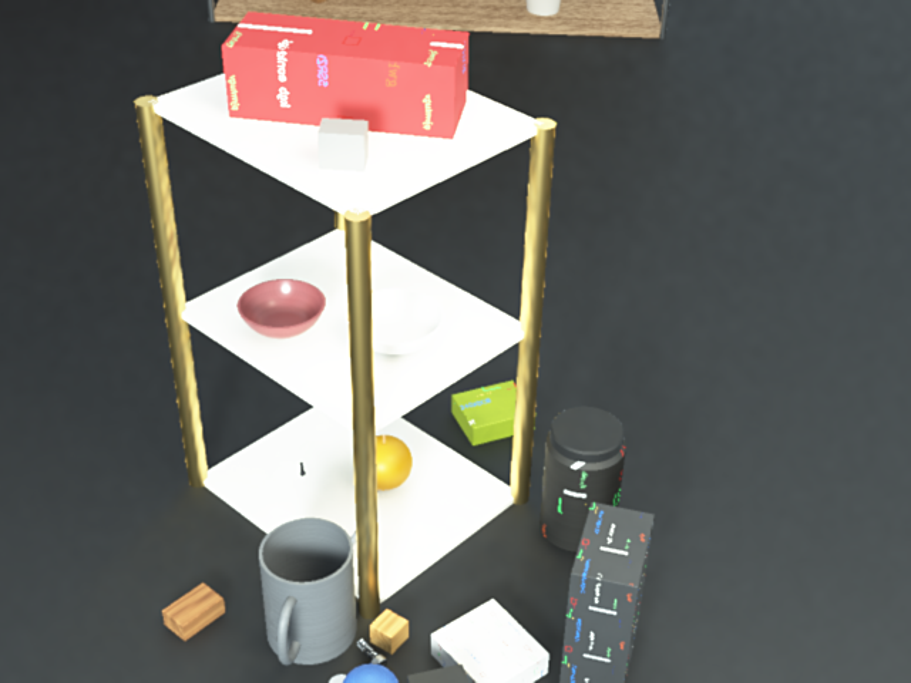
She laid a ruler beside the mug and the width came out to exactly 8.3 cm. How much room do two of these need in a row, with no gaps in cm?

16.6

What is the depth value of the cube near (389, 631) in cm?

123.9

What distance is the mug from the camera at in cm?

118.7

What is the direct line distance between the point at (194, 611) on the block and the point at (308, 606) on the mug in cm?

14

